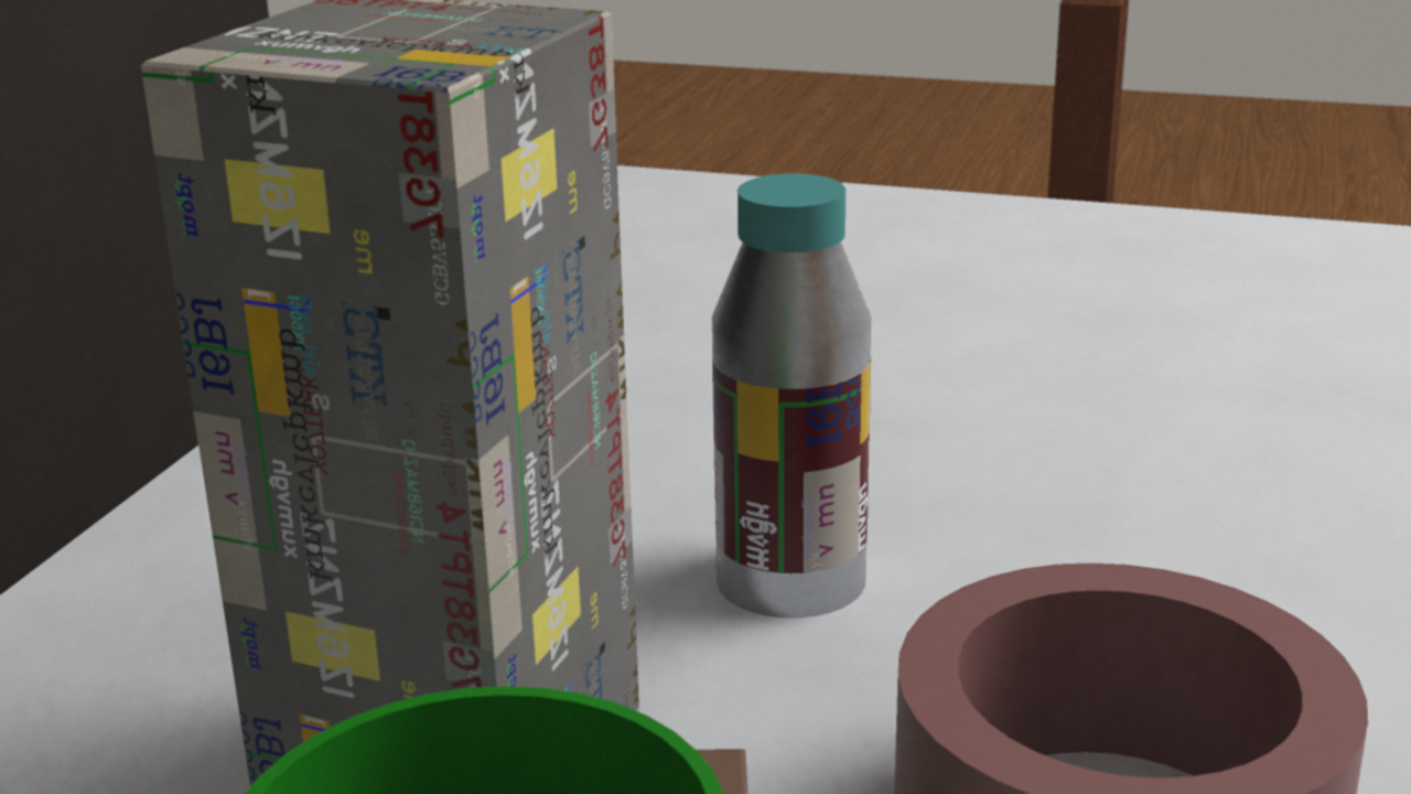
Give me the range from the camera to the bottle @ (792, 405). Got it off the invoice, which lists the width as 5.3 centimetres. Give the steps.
Physical span ≈ 5.3 cm (as stated)
Edge pixels: (712, 396), (870, 396)
Apparent span = 870 − 712 = 158 px
Focal length ≈ 1770 px
Depth = focal length × physical span / apparent span = 1770 × 5.3 / 158 = 59.4 cm
